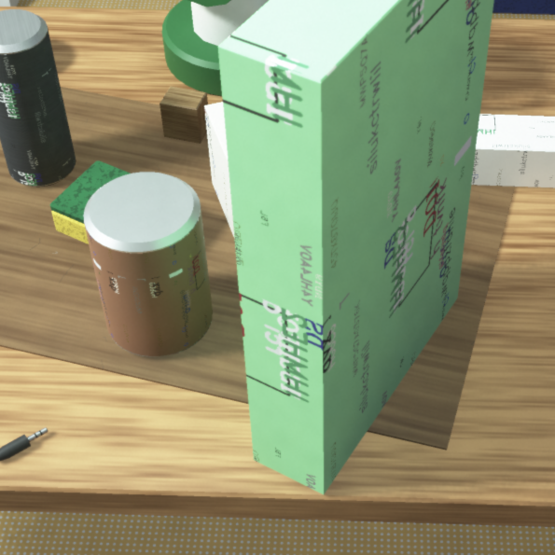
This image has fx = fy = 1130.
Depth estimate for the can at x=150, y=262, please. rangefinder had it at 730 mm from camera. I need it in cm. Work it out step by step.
Depth ≈ 73.0 cm (your figure)
No estimate is needed, so the answer is 73.0 cm.
